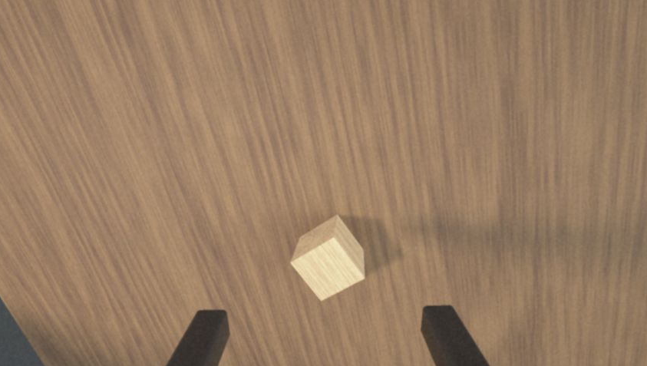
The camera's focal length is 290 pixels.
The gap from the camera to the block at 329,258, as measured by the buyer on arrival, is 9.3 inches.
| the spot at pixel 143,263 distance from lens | 12.4 inches. |
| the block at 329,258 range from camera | 9.3 inches. |
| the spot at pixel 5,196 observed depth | 12.1 inches. |
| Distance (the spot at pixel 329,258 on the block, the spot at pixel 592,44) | 10 inches. |
